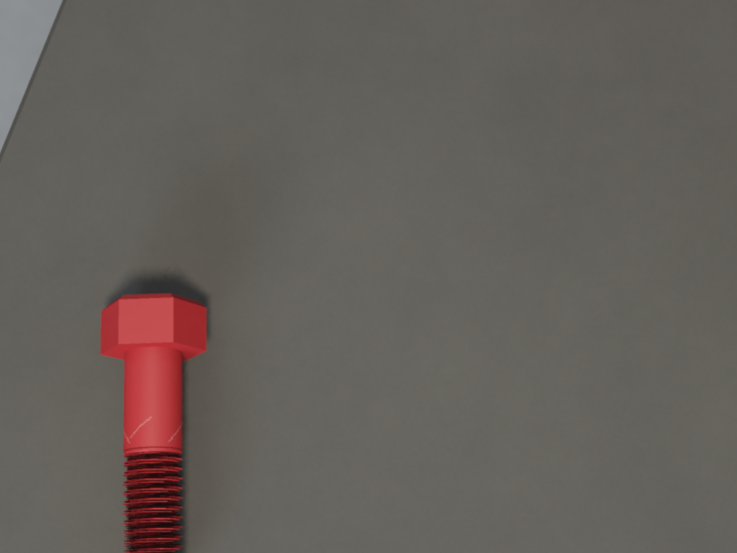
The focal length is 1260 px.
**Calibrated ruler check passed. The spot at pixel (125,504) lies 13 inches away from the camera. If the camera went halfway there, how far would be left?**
6.5 inches

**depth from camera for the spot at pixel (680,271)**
14.2 inches

